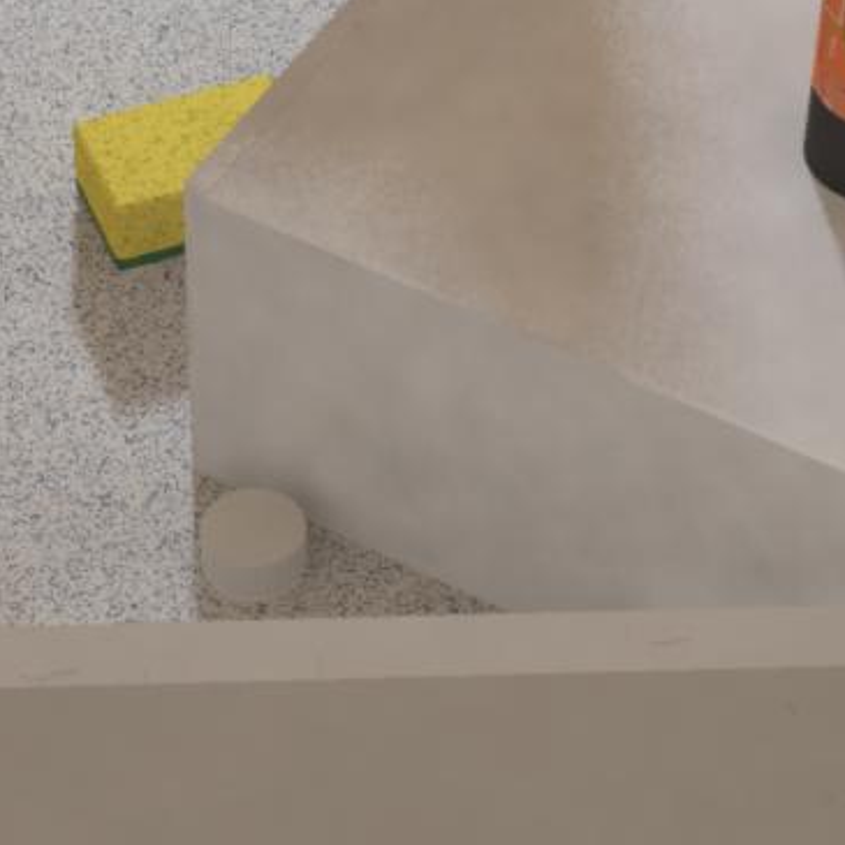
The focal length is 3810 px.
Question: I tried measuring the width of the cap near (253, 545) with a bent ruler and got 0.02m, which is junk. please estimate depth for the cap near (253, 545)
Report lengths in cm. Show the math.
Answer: Real size ≈ 4.2 cm
Opposite edges: (202, 544), (304, 544)
Size in the image = 304 - 202 = 102 px
Distance = focal length * real size / size in the image = 3810 * 4.2 / 102 = 156.9 cm
